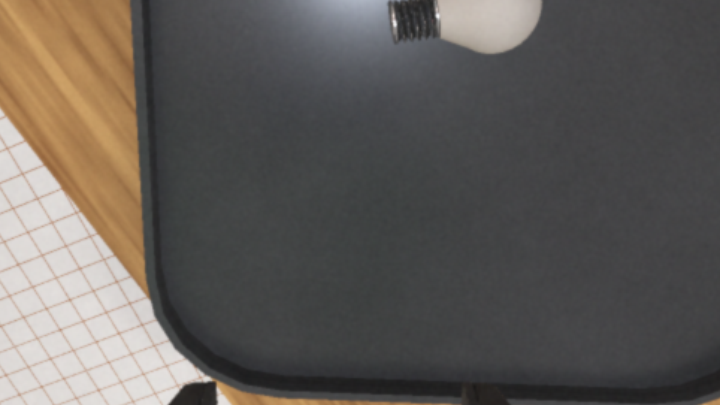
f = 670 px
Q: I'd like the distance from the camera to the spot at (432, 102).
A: 19.6 cm
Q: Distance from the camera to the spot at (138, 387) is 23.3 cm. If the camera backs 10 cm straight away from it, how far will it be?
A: 33.3 cm
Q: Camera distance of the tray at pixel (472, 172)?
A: 20.5 cm
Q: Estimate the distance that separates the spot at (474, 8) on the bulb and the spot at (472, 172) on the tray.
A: 5.6 cm
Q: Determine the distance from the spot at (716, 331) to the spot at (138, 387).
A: 19.8 cm
